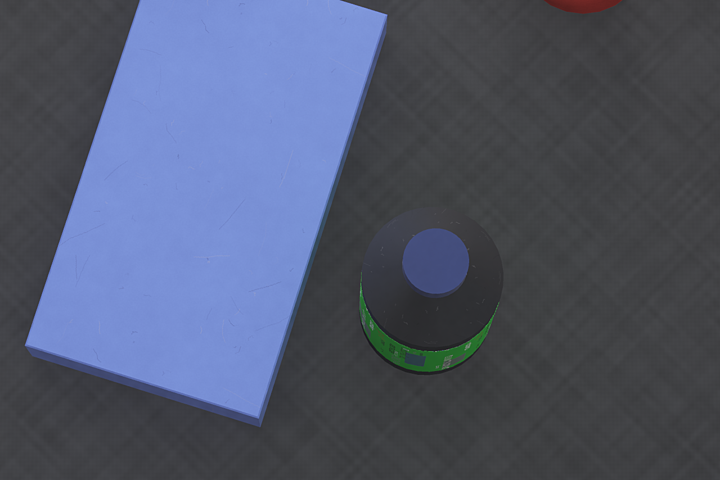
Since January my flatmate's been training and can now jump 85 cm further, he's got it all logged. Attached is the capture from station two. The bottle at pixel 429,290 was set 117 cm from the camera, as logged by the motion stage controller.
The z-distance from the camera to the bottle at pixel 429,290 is 117 cm.
